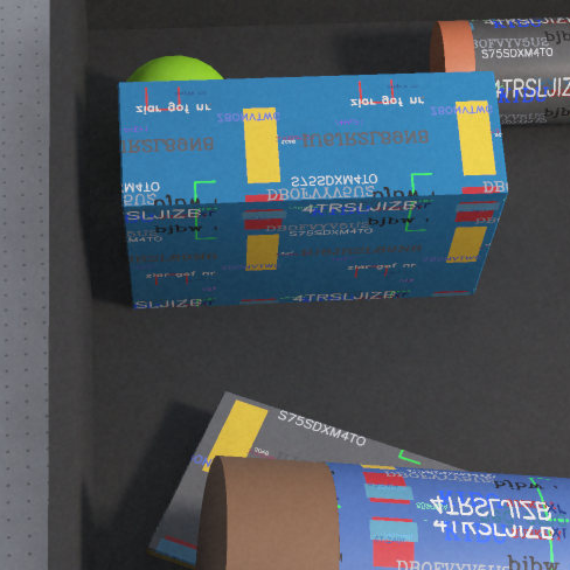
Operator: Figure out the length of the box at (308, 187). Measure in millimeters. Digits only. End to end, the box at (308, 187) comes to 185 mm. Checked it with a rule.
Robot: 185
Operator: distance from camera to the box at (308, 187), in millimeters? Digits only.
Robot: 841
